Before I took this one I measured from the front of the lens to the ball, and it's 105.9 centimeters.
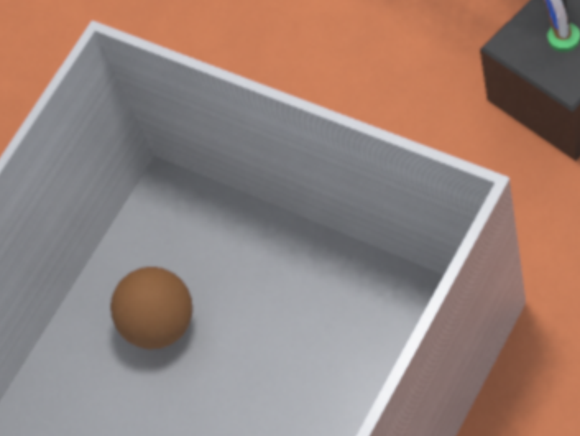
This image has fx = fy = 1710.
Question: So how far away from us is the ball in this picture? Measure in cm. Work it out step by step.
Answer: Depth = 105.9 cm (as stated)
Answer: 105.9 cm
